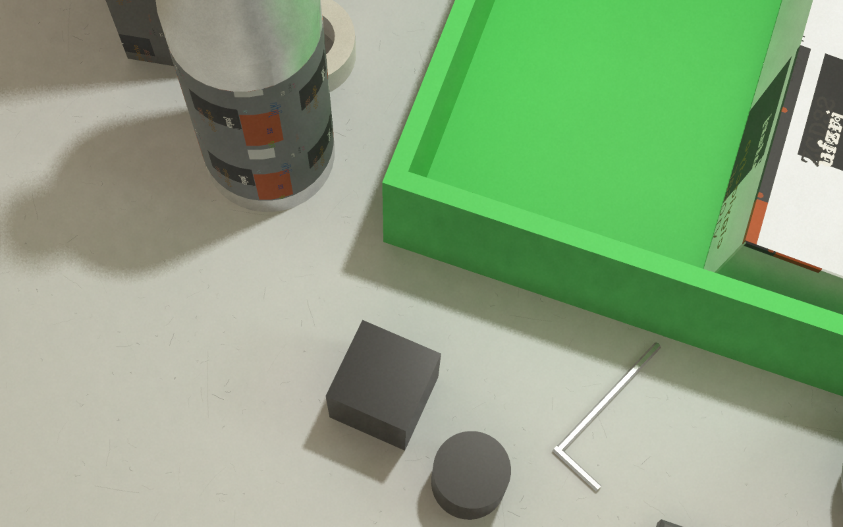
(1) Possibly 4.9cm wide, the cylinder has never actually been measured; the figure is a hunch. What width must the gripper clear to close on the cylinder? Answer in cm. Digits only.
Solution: 3.6
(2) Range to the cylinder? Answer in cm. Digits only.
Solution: 60.3
